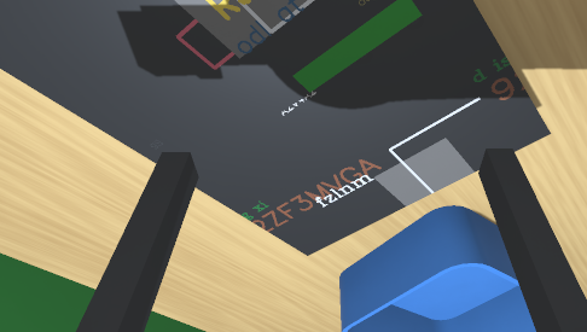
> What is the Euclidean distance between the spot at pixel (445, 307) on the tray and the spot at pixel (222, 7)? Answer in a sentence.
The spot at pixel (445, 307) on the tray and the spot at pixel (222, 7) are 33.1 centimetres apart.
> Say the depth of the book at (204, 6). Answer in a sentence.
In camera coordinates, the book at (204, 6) has a depth of 15.1 centimetres.
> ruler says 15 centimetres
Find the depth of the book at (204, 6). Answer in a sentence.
Measured from the camera, the book at (204, 6) is 15 centimetres away.
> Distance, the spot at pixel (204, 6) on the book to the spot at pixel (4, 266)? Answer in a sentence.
Going straight from the spot at pixel (204, 6) on the book to the spot at pixel (4, 266) covers 53.2 centimetres.
